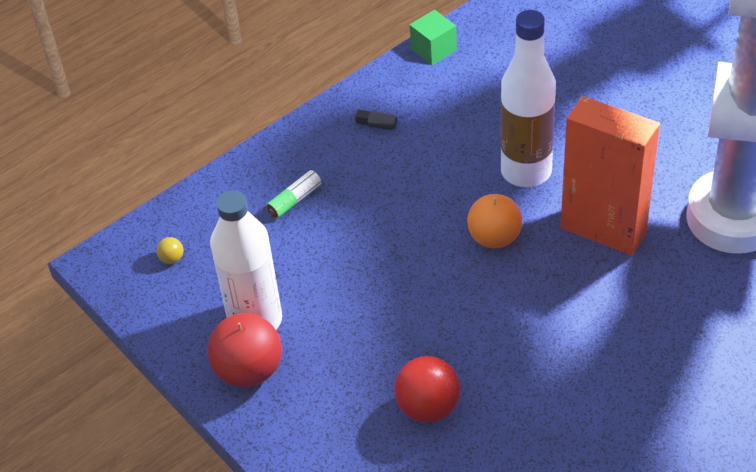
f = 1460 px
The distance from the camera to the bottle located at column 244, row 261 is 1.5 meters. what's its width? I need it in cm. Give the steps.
Depth = 150.0 cm (given)
Edges: (215, 267), (271, 256)
Apparent size = √((271 - 215)² + (267 - 256)²) = 57 px
Physical size = depth · apparent size / focal length = 150.0 · 57 / 1460 = 5.9 cm
